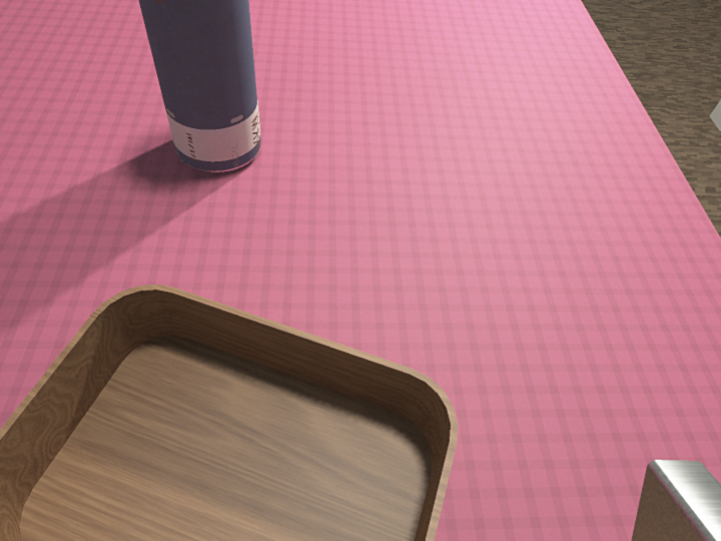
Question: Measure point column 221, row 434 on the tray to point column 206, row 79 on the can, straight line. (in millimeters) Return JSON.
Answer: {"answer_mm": 175}

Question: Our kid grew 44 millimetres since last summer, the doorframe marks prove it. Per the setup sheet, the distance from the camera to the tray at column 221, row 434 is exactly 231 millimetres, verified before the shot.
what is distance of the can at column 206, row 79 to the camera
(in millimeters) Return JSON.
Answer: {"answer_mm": 278}

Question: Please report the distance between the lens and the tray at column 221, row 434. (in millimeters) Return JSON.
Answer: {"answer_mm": 231}

